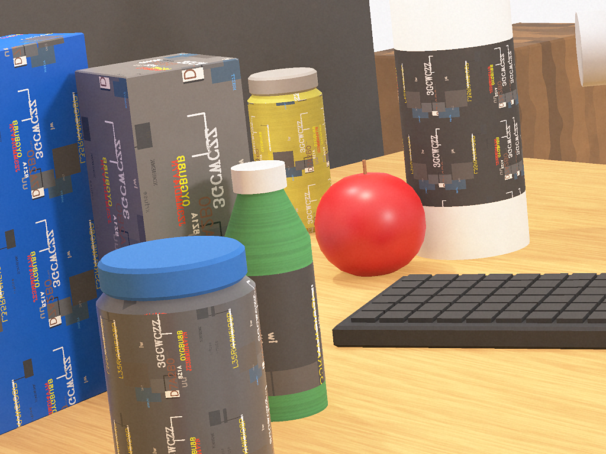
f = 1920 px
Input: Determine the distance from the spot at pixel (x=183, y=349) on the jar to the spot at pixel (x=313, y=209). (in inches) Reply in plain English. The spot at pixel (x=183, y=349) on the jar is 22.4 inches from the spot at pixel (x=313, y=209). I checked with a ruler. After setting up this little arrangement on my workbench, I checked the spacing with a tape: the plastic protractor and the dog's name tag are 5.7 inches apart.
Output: According to the information above, 22.4 inches.
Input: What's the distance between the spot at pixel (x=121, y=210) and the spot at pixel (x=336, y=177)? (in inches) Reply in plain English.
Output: 23 inches
